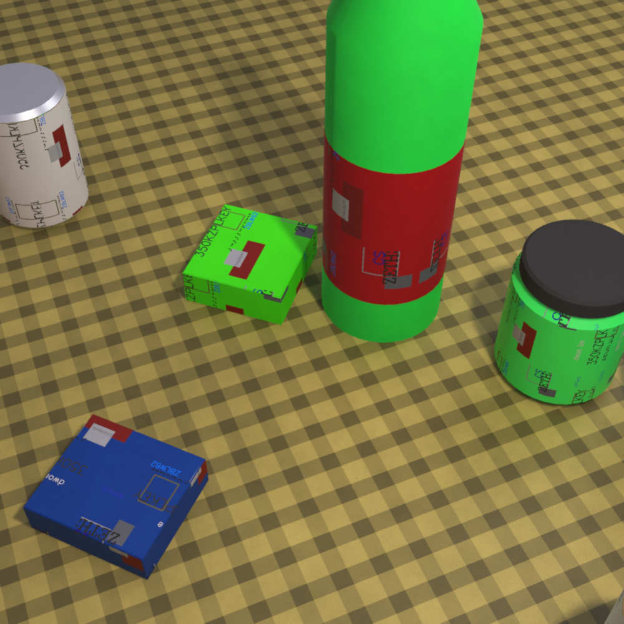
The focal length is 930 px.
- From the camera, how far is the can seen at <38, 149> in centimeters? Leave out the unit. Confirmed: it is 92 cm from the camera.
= 92
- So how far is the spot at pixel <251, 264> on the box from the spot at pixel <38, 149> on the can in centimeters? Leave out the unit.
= 24
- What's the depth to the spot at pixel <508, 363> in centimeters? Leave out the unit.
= 84
